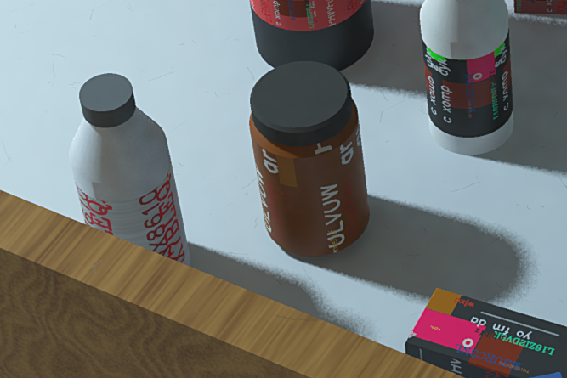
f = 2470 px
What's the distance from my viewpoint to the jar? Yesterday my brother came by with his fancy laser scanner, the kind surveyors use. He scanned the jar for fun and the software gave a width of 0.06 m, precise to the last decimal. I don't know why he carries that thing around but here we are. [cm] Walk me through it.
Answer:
Physical size = 6.0 cm (given)
Edges: (255, 165), (361, 150)
Apparent size = sqrt((361 - 255)**2 + (165 - 150)**2) = 107 px
Depth = focal length * physical size / apparent size = 2470 * 6.0 / 107 = 138.5 cm
